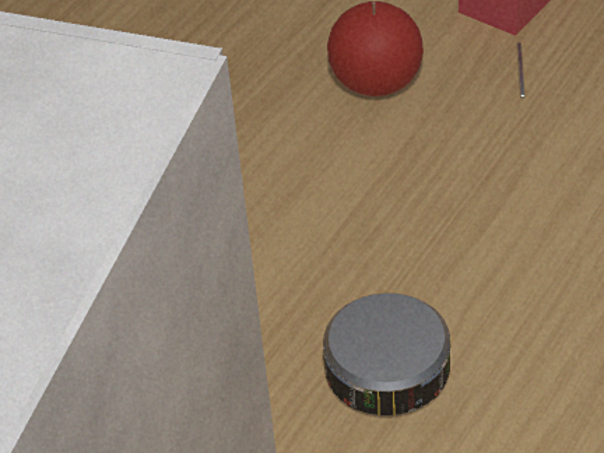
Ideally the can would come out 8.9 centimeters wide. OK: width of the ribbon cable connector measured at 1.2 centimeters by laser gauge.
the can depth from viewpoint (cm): 100.2
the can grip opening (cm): 8.2
